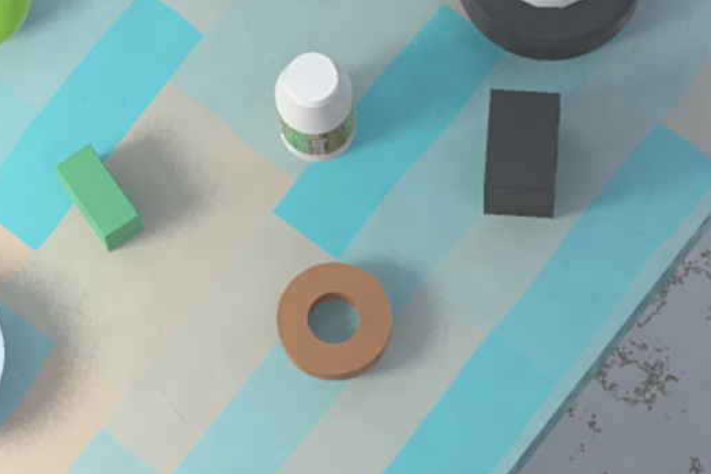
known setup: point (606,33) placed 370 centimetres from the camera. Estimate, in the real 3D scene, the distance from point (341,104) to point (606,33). 22 centimetres
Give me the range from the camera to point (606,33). 370 centimetres
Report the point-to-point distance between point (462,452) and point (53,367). 31 centimetres
